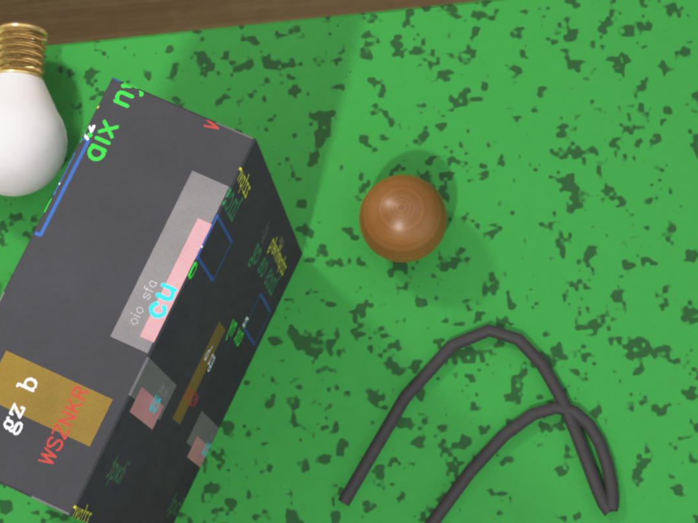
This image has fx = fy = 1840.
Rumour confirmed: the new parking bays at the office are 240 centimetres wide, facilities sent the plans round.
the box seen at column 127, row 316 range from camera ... 70.6 centimetres
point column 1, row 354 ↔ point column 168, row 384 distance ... 7.6 centimetres
